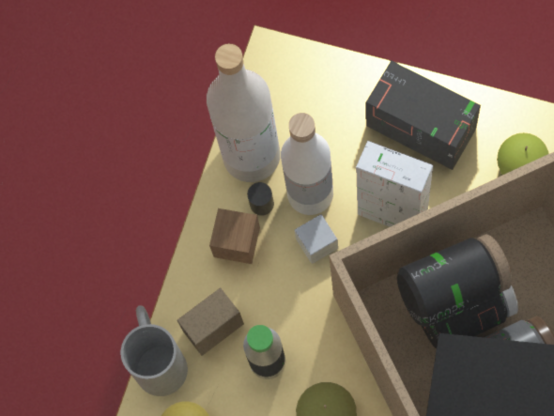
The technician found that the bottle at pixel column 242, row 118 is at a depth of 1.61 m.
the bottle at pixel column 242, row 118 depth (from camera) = 1.61 m
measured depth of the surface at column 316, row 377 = 1.71 m
